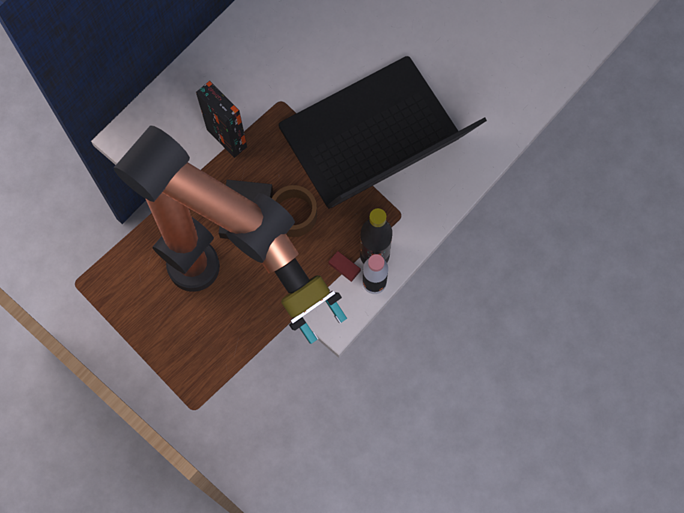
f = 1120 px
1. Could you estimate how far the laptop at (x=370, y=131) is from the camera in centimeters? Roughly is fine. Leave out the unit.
231
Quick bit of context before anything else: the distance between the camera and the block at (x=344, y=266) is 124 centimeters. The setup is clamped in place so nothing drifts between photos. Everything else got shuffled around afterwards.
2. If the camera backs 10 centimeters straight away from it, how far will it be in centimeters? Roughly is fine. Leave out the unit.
134
